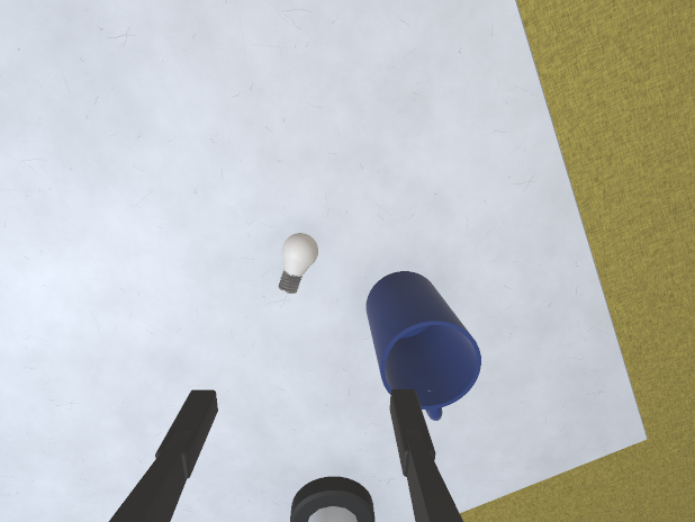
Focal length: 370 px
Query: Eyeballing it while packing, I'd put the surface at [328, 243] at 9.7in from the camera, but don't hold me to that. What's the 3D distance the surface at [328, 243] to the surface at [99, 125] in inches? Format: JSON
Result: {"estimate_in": 7.8}
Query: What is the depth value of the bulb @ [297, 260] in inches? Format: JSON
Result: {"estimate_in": 11.5}
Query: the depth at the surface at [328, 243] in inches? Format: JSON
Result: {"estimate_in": 12.6}
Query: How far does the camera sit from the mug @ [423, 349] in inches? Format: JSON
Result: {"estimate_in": 12.6}
